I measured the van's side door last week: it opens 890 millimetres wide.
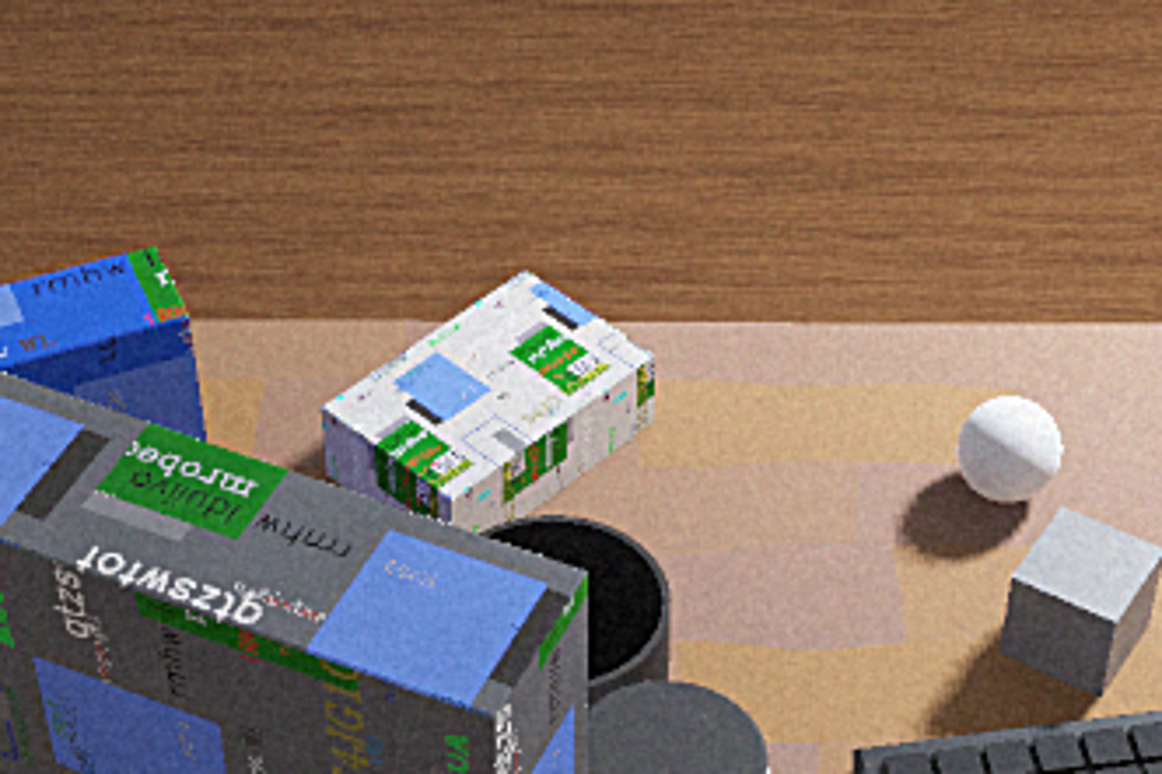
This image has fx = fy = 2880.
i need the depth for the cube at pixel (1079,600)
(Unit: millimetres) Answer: The distance between the lens and the cube at pixel (1079,600) is 1093 millimetres.
